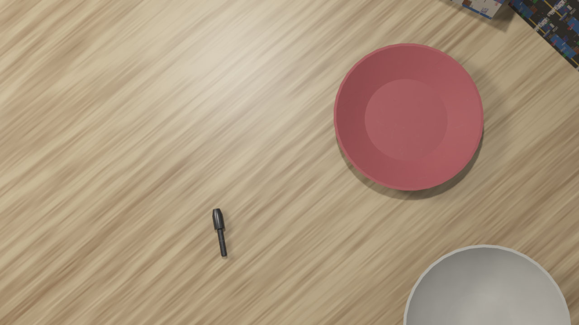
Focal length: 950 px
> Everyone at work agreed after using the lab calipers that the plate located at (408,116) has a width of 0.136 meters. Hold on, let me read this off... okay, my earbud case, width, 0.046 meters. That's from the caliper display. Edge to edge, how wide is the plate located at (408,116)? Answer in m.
0.136 meters.
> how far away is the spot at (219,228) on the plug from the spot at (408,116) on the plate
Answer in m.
Approximately 0.203 meters.
